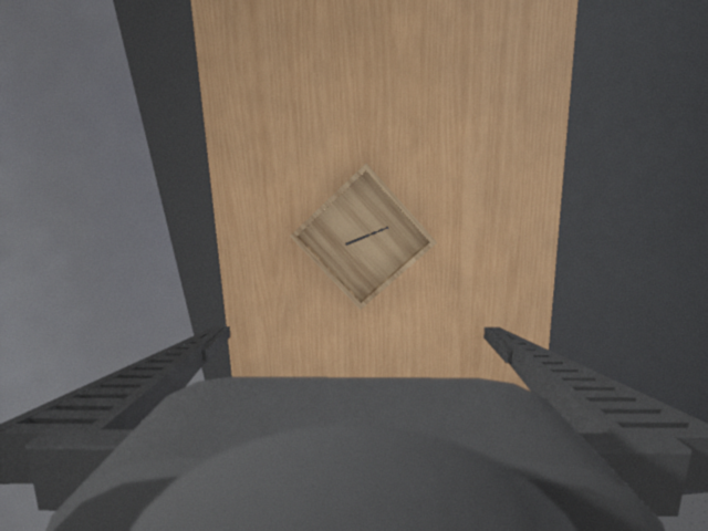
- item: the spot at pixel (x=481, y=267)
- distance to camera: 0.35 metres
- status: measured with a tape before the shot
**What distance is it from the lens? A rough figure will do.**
0.35 metres

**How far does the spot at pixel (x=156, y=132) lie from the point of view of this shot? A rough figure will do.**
0.33 metres

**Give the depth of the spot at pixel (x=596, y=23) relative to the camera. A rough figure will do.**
0.31 metres

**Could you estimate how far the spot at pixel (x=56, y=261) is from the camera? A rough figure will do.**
0.48 metres

